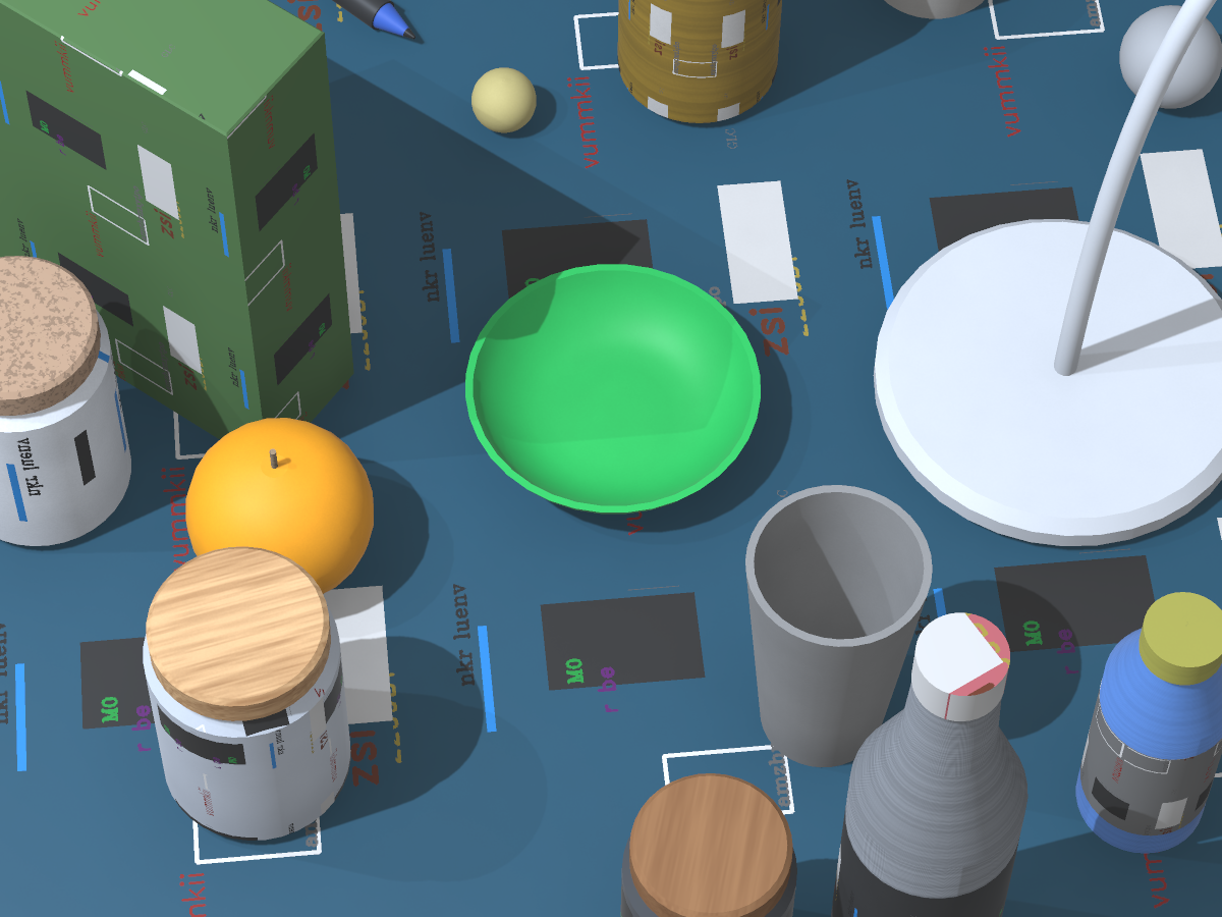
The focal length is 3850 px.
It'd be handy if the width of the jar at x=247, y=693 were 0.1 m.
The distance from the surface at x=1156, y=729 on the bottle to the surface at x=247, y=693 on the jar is 0.32 m.
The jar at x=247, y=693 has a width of 0.07 m.
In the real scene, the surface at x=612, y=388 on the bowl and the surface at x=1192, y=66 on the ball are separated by 0.28 m, point to point.
